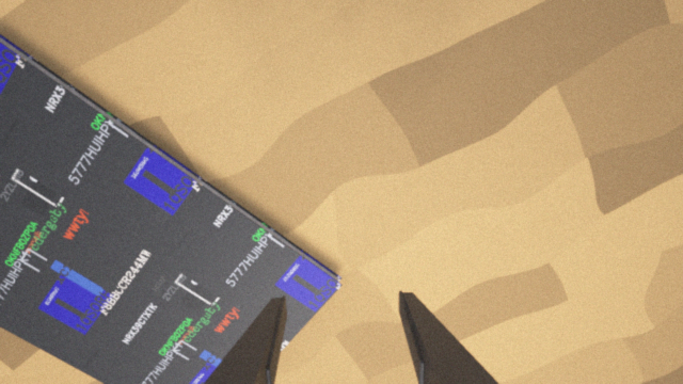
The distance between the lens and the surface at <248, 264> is 24.7 cm.
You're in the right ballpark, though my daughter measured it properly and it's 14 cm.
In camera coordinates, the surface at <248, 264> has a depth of 14 cm.
